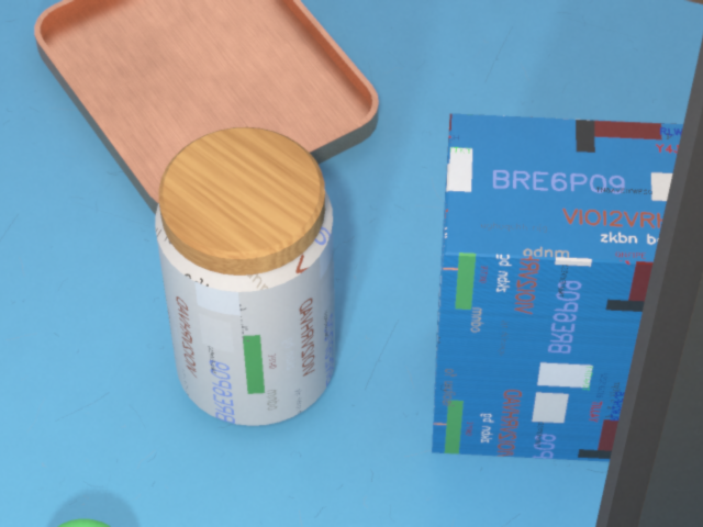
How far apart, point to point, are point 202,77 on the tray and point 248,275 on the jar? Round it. roughly 23 cm
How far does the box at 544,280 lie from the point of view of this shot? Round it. roughly 71 cm
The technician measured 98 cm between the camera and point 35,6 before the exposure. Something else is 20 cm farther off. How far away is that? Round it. 118 cm
